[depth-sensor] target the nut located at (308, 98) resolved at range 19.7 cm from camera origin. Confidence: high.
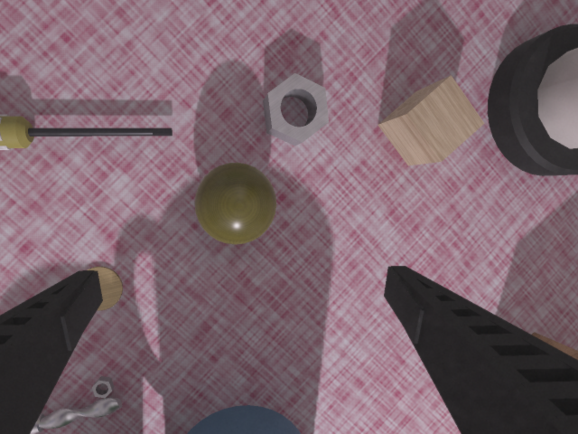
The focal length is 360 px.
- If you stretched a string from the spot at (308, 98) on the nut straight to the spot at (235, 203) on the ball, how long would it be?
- A straight line from the spot at (308, 98) on the nut to the spot at (235, 203) on the ball would be 7.6 cm long.
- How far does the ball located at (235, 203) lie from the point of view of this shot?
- The ball located at (235, 203) sits 16.1 cm from the camera.
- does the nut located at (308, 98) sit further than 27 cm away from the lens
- Nope.
